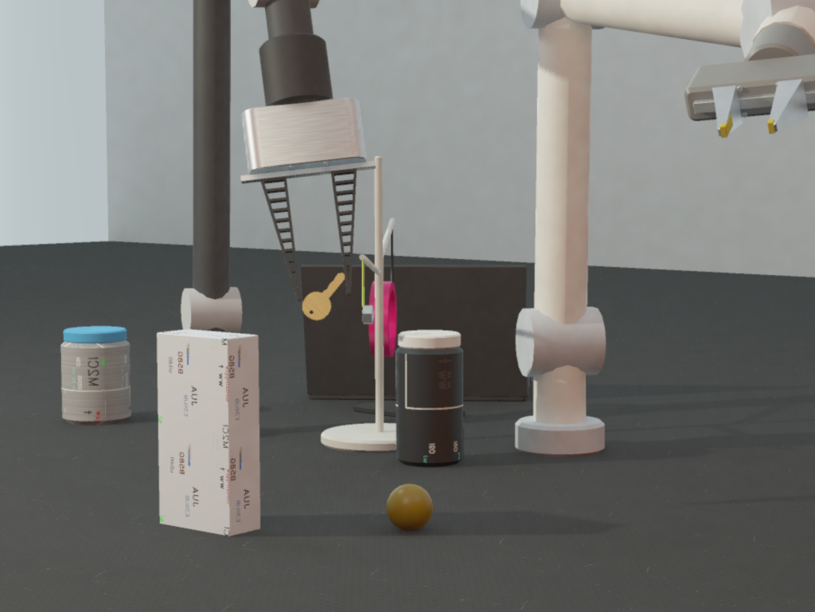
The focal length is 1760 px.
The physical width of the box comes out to 0.1 m.
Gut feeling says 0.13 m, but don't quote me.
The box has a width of 0.1 m.
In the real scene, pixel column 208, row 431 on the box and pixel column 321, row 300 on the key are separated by 0.18 m, point to point.
